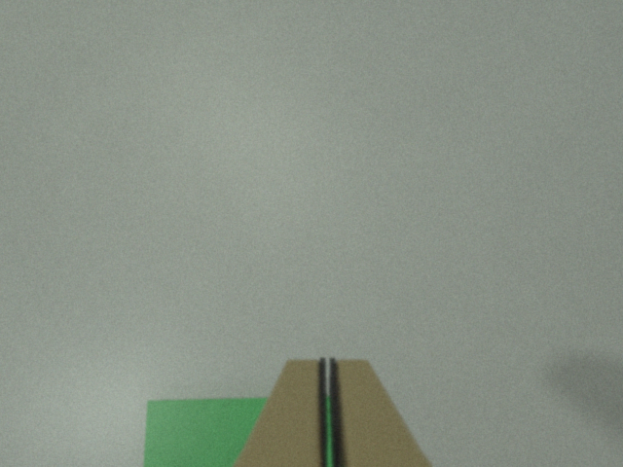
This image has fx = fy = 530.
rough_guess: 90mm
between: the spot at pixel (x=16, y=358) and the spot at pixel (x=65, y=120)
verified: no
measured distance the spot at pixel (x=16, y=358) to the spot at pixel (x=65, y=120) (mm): 111
